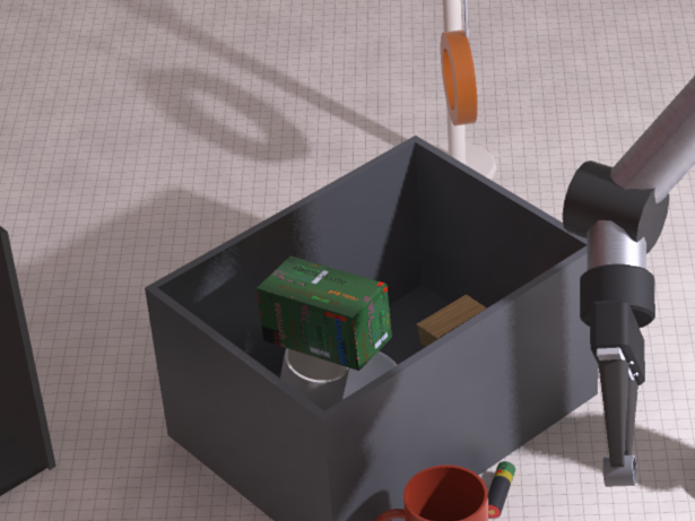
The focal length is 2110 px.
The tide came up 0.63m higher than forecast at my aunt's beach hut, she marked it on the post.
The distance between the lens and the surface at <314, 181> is 2.8m.
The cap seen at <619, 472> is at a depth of 1.91m.
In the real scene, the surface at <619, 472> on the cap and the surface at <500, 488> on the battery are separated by 0.4m, point to point.
